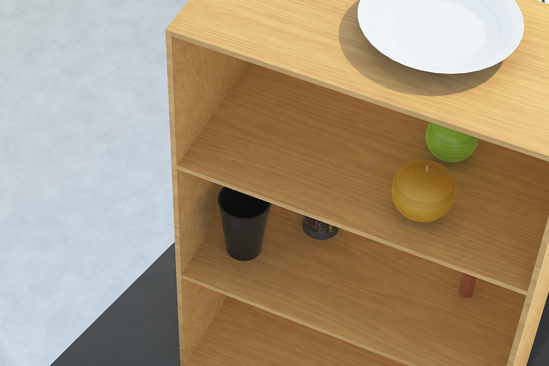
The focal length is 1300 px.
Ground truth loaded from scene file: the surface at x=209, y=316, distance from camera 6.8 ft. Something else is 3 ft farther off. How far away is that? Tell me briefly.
Going by the figure you gave, it's 9.8 ft.
